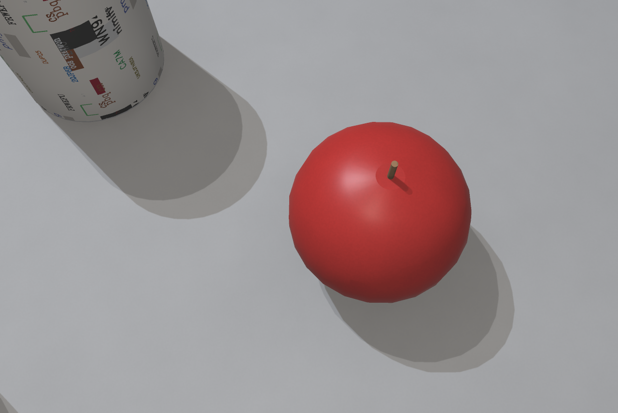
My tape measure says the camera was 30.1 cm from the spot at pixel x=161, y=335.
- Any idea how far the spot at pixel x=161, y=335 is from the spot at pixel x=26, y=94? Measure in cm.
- 18.1cm.
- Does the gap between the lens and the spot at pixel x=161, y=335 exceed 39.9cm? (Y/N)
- N.
